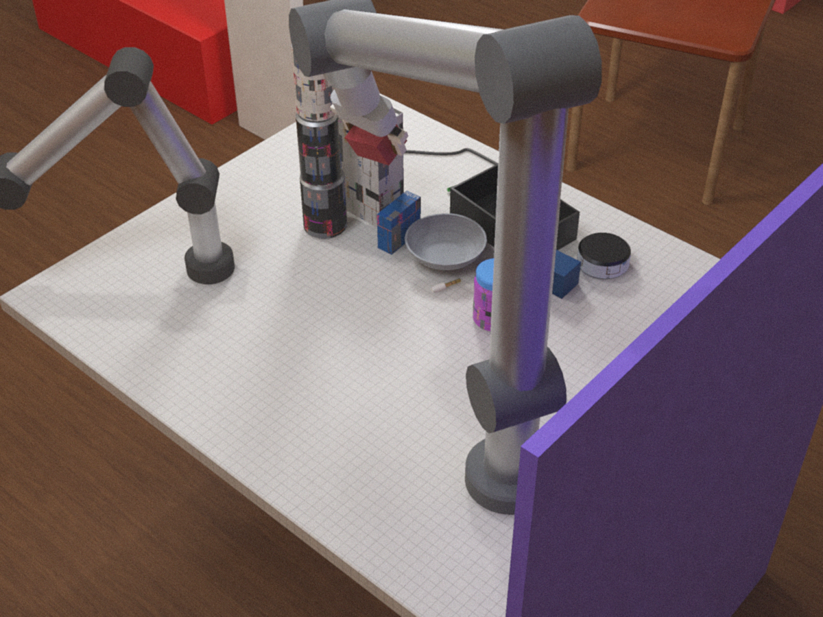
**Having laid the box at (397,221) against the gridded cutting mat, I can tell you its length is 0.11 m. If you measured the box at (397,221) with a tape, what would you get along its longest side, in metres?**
I'll go with the given 0.11 m.

